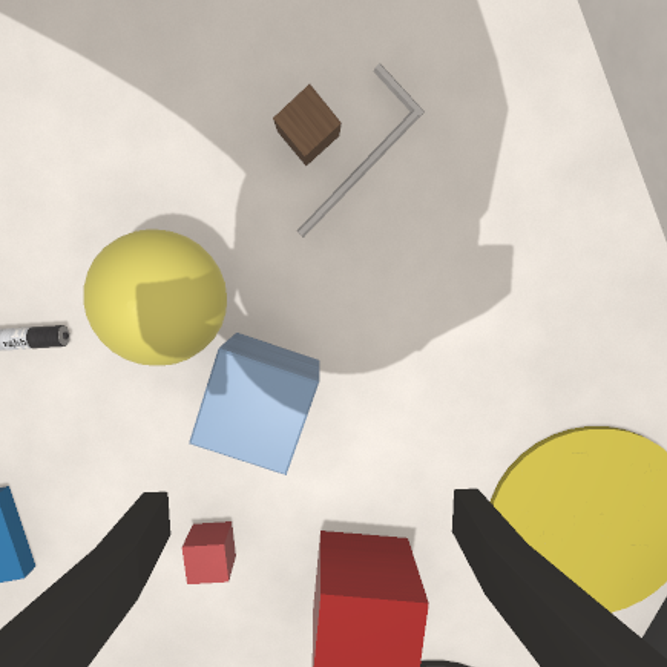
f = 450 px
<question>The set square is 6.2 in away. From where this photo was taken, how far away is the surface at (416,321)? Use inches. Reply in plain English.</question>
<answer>The camera sees the surface at (416,321) at a depth of 8.7 in.</answer>
